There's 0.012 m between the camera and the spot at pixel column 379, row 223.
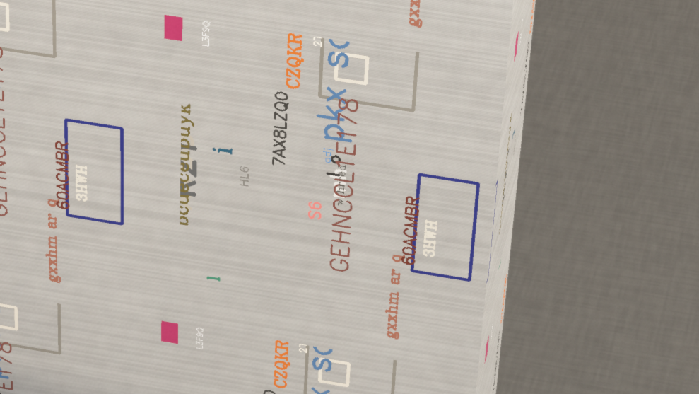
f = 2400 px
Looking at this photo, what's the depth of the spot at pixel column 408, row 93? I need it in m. Approximately 0.695 m
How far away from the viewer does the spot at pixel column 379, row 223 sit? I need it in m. Roughly 0.721 m. The 0.012 m figure must have the wrong number or unit.
